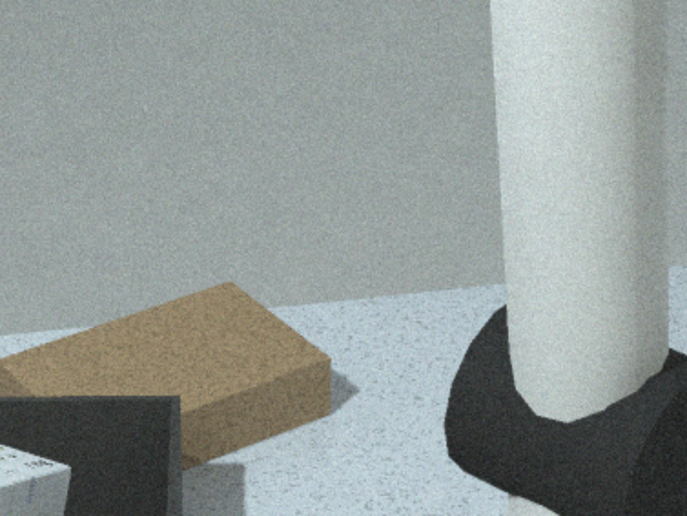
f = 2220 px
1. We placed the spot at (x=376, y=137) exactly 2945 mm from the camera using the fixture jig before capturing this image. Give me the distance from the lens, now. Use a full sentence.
In camera coordinates, the spot at (x=376, y=137) has a depth of 2945 mm.
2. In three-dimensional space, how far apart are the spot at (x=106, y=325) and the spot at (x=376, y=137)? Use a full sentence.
Taking depth into account, the spot at (x=106, y=325) and the spot at (x=376, y=137) are 1792 mm apart.
